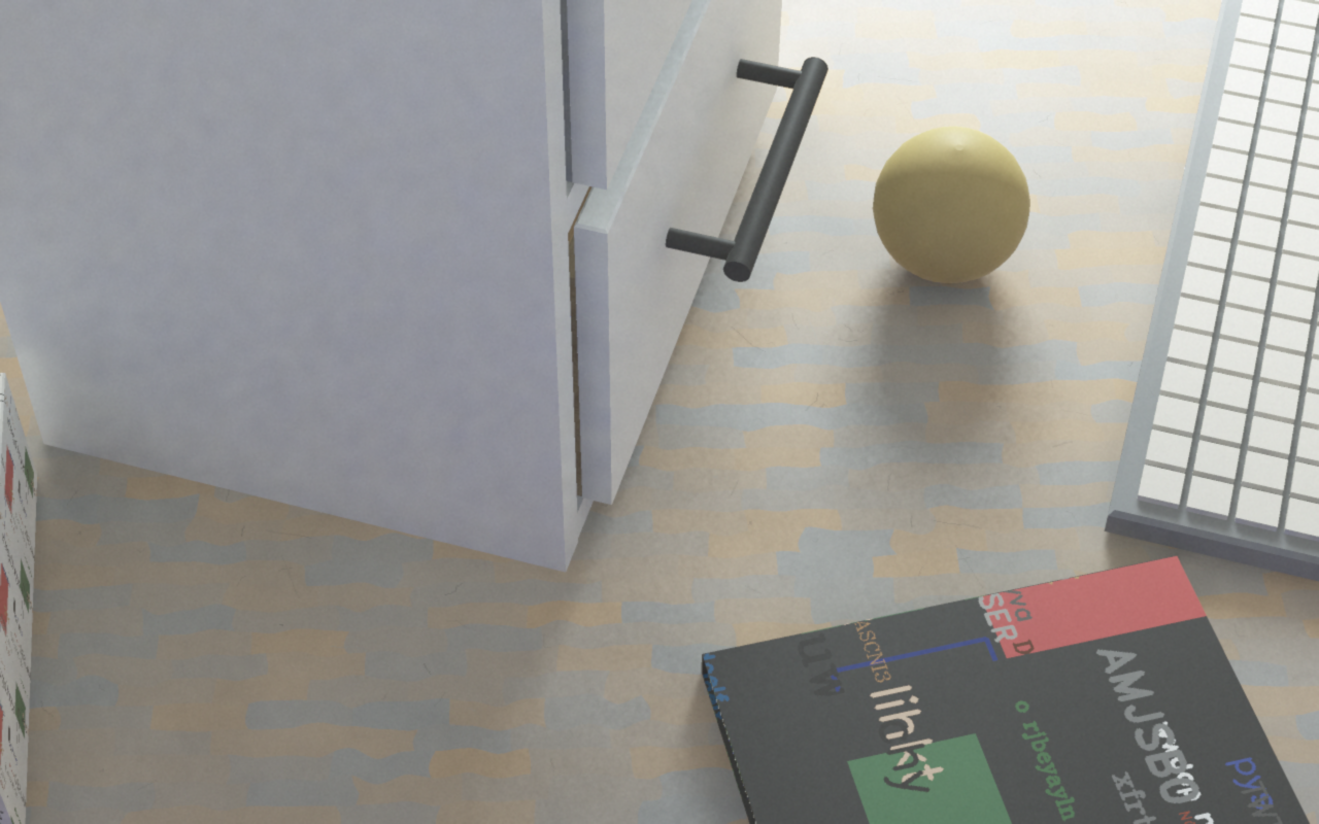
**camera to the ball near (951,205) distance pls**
~95.4 centimetres

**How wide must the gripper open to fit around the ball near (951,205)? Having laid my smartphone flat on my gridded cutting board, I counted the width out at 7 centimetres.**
~6.5 centimetres

